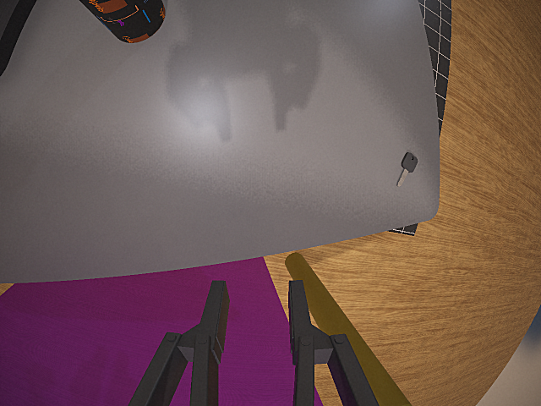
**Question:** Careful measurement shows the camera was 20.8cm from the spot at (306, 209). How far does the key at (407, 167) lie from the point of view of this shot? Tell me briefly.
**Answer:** The camera is 21.4cm from the key at (407, 167).

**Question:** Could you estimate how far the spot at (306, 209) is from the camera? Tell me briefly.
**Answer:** Depth: 20.8cm.

